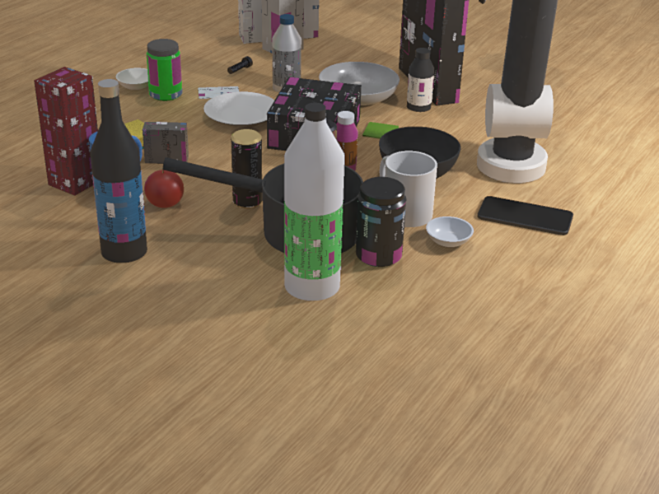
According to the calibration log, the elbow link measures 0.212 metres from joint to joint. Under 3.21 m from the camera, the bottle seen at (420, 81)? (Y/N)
Y
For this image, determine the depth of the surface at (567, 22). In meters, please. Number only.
2.7
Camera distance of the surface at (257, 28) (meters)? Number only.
2.53
